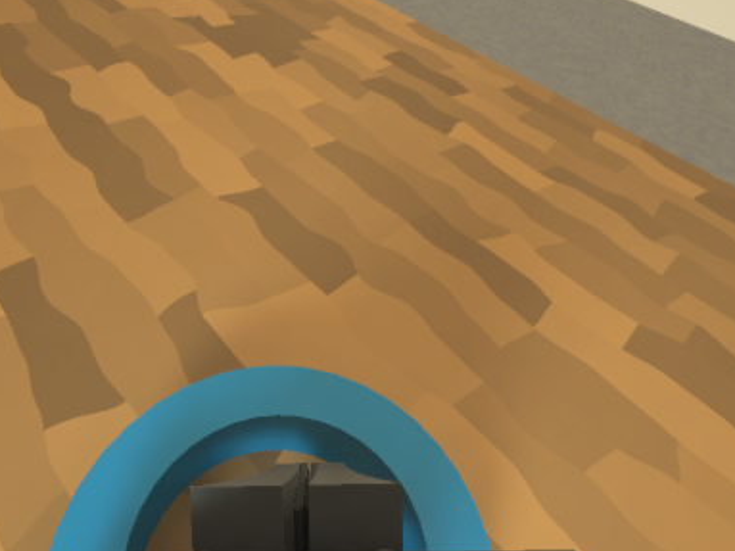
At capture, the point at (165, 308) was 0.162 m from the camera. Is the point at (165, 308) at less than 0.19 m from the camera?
Yes.
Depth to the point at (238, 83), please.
0.27 m.
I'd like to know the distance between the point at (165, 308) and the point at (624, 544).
0.147 m.
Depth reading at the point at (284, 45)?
0.313 m.
